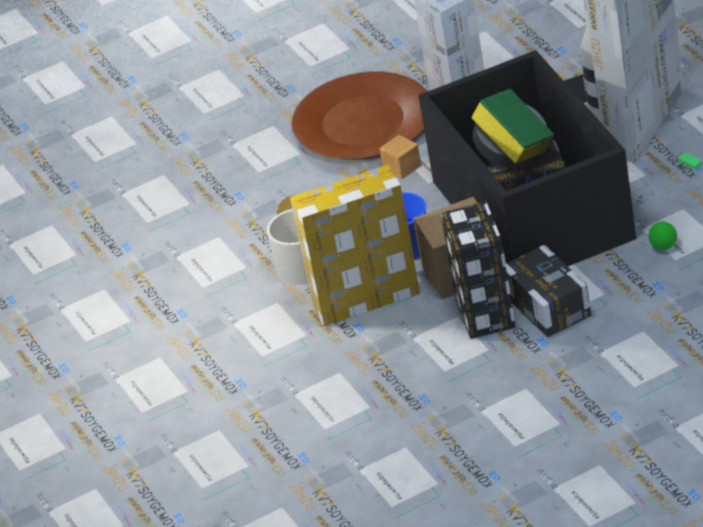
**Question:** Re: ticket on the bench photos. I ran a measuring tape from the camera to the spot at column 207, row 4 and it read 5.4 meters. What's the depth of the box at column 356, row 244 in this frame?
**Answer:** 4.63 meters.

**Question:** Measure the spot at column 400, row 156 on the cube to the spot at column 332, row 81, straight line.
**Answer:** 0.28 meters.

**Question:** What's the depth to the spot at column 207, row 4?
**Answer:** 5.4 meters.

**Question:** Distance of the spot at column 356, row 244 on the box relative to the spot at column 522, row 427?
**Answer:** 0.38 meters.

